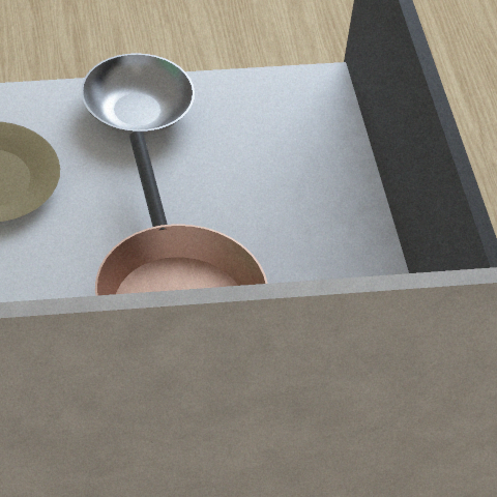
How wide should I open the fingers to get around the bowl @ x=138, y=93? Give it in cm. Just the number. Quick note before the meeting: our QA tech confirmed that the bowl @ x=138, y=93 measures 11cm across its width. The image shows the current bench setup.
11
